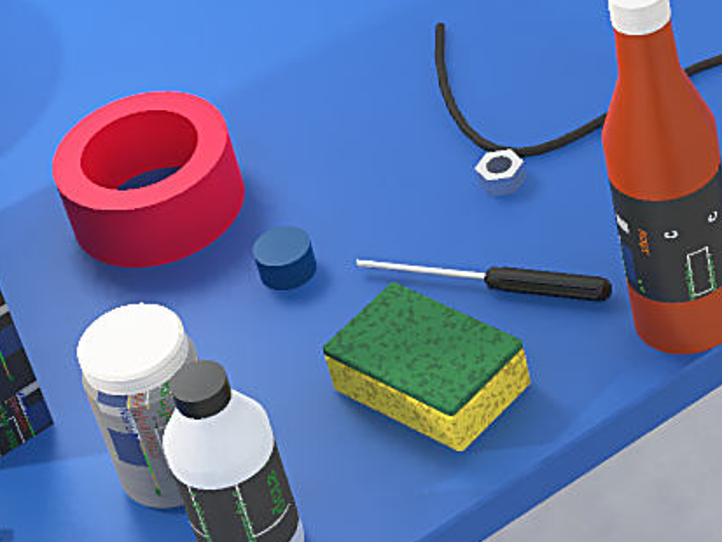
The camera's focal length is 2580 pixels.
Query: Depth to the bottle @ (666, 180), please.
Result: 4.5 feet
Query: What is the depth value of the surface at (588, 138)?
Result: 5.2 feet
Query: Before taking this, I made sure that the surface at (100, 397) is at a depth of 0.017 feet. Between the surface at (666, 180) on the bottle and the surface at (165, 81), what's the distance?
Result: 1.6 feet
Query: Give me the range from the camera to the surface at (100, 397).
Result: About 4.5 feet, going by the photo. Is 0.017 feet a typo?
